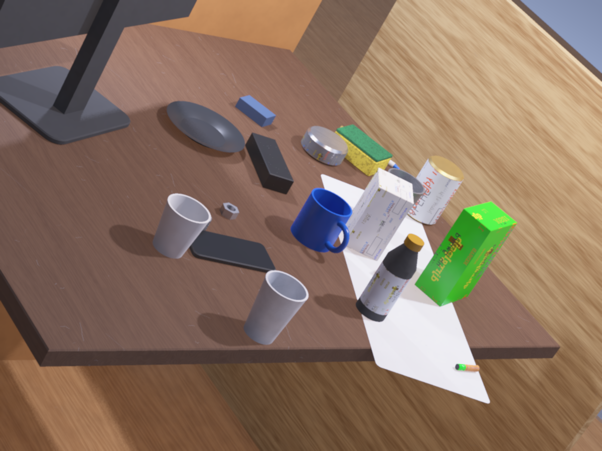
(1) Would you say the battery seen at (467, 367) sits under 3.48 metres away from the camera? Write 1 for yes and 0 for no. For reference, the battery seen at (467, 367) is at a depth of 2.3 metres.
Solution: 1
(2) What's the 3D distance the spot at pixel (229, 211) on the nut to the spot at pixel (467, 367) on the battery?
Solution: 0.45 metres
